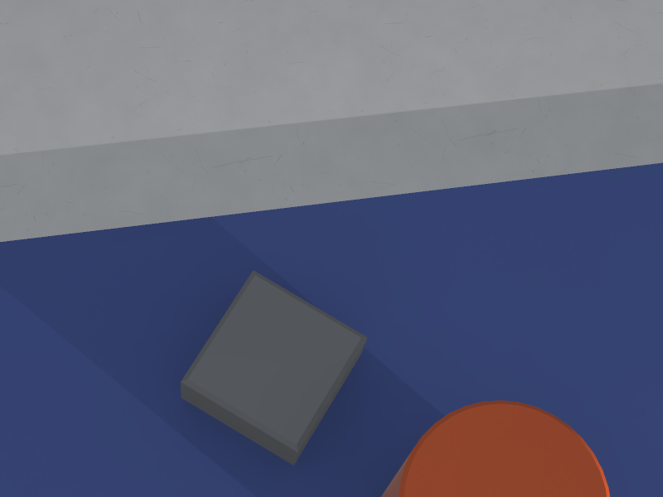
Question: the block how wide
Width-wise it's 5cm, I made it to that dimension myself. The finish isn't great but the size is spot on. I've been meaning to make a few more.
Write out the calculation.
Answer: Physical size = 5.0 cm (from the question)
Answer: 5.0 cm
